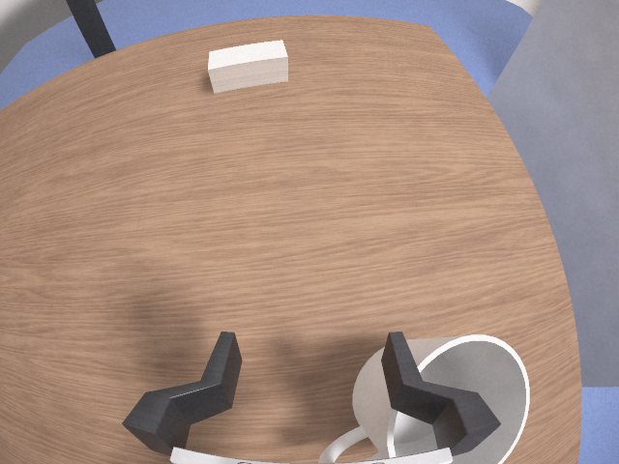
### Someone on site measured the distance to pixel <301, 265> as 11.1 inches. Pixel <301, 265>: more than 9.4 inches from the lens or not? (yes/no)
yes

